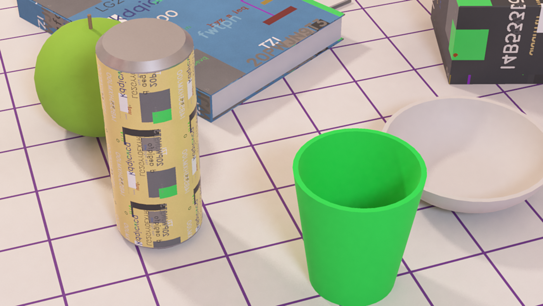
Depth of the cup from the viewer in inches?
20.8 inches

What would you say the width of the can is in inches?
2 inches

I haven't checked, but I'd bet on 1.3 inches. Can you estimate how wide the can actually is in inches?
2 inches

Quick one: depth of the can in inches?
21.6 inches

